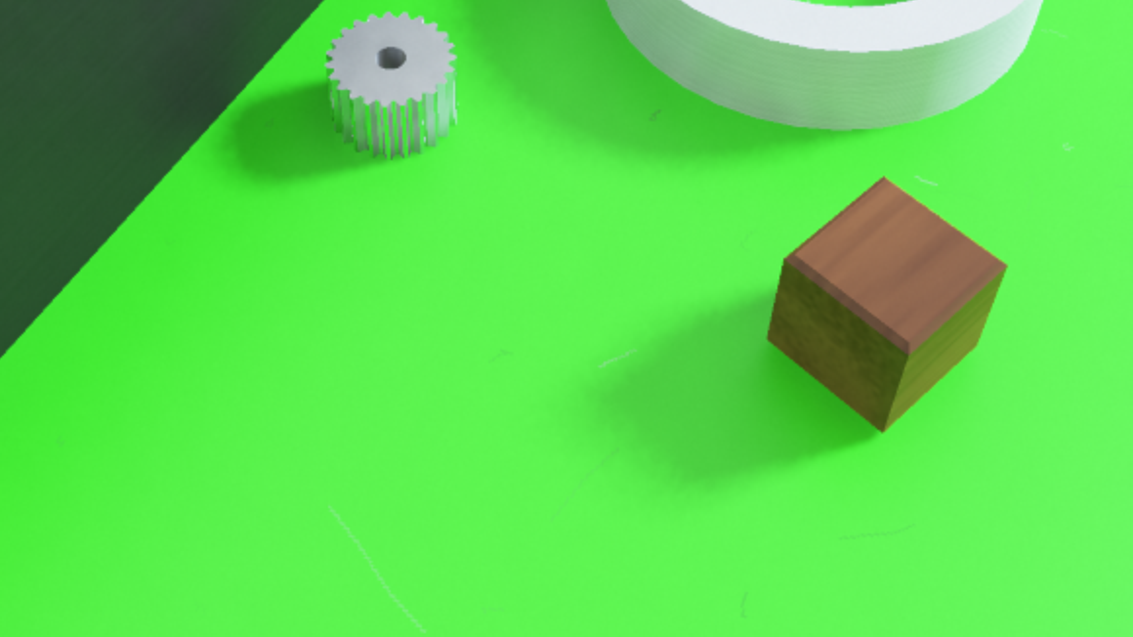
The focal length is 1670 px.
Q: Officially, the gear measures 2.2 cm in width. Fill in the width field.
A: 2.2 cm.
